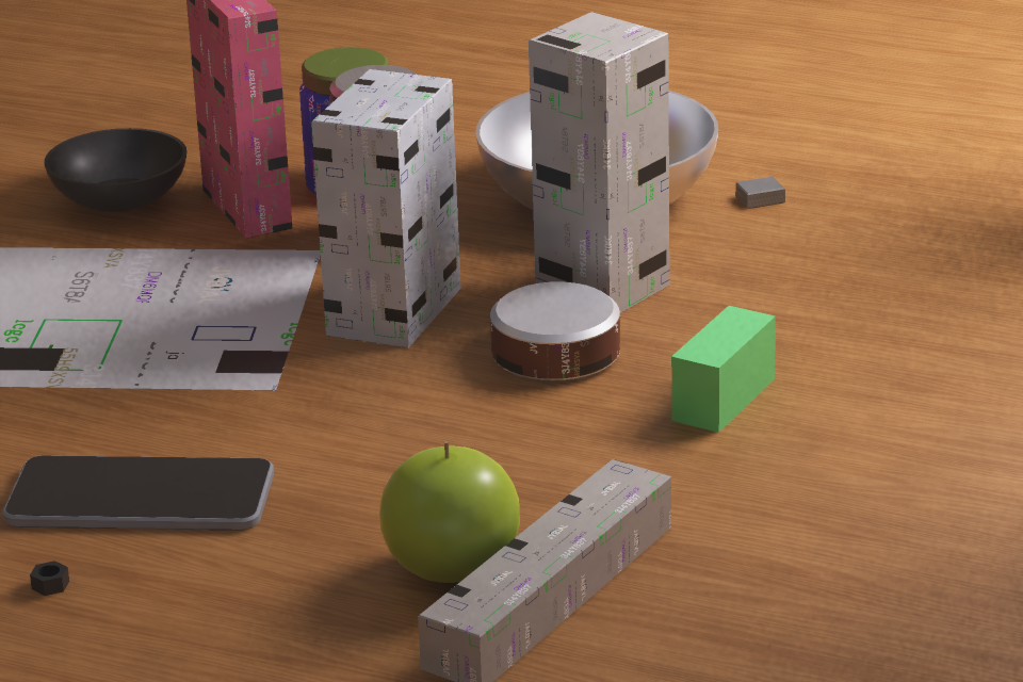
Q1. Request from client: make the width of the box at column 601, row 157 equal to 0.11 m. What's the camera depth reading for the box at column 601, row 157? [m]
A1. Estimated at 1.86 m.

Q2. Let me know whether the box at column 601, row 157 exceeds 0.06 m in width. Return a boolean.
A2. true

